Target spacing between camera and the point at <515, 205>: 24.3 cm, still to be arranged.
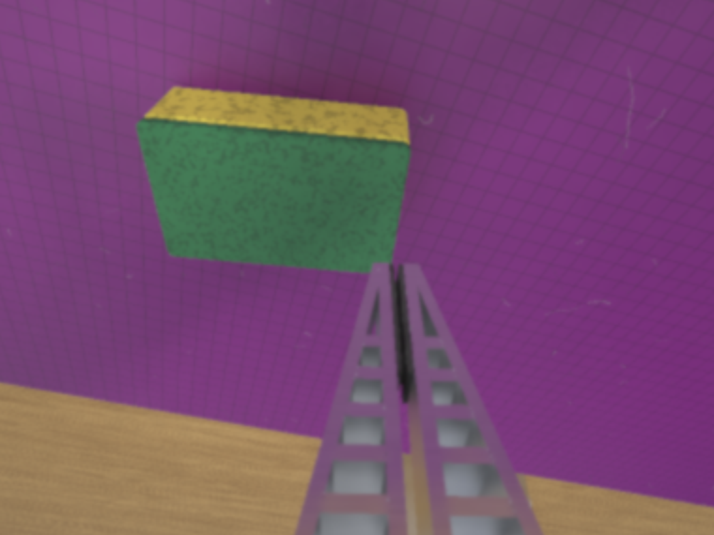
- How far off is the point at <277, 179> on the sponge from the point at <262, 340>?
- 16.2 cm
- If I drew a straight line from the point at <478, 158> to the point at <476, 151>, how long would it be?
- 0.4 cm
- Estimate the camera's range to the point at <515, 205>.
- 22.4 cm
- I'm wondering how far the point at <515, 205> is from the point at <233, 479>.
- 226.7 cm
